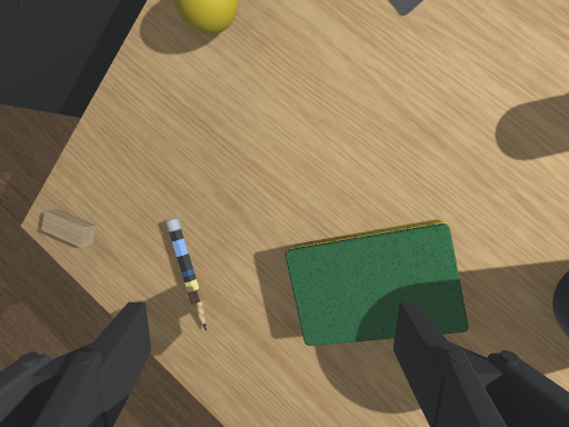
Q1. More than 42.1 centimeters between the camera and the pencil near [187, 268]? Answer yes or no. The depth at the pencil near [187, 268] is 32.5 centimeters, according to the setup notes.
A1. no

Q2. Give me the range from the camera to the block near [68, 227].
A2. about 34.9 centimeters

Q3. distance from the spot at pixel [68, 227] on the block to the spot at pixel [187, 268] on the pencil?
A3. about 13.1 centimeters

